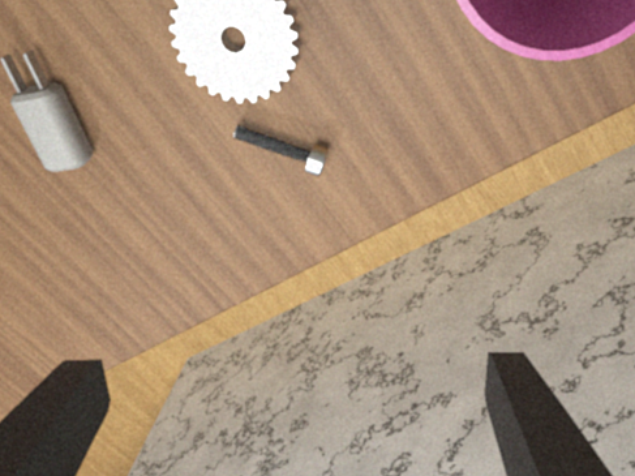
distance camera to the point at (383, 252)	110.7 cm
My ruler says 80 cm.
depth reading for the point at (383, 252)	80 cm
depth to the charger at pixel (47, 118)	23.8 cm
